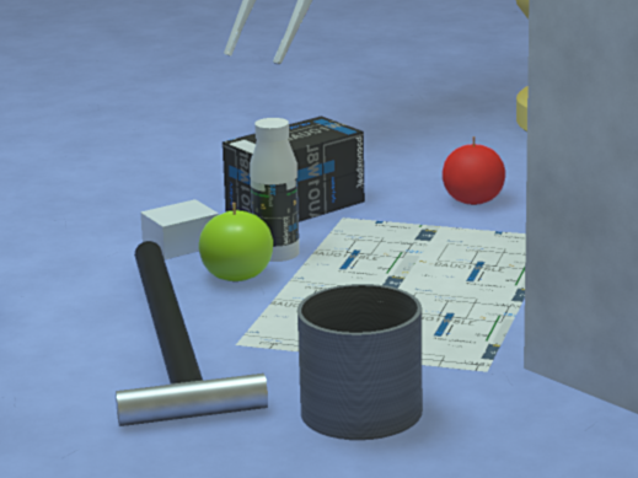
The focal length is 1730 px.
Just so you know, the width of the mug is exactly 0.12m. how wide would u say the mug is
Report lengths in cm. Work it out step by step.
Real size ~ 12.0 cm (your figure)
So the width is 12.0 cm.
